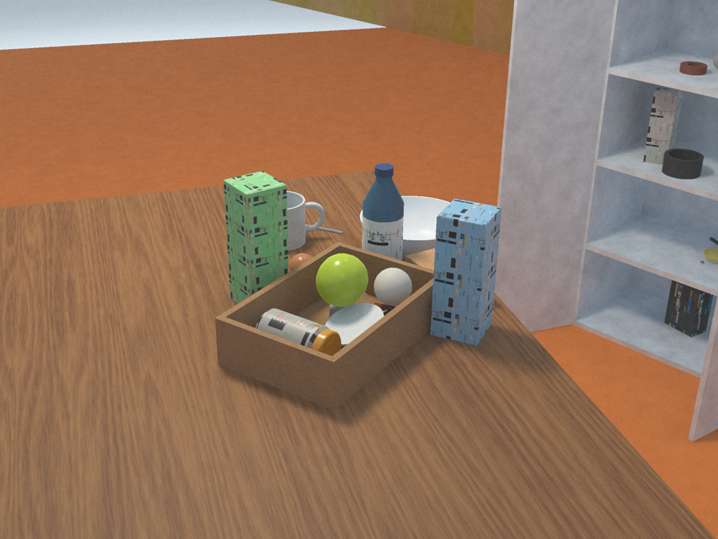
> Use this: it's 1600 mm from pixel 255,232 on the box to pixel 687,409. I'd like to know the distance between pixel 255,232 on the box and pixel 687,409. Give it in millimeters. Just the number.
1600
